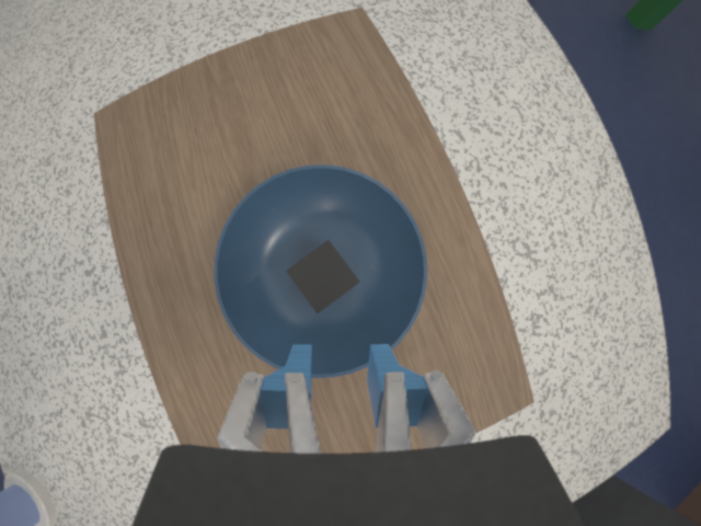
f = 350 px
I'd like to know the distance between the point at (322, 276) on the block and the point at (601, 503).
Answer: 0.618 meters
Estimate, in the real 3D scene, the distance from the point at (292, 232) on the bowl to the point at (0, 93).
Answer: 0.541 meters
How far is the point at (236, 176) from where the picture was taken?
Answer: 0.306 meters
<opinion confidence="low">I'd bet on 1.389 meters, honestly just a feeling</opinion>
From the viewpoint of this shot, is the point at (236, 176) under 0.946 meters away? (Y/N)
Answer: Y
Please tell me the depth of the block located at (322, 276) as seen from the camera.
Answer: 0.257 meters
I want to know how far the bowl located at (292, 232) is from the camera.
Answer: 0.299 meters
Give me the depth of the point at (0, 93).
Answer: 0.303 meters
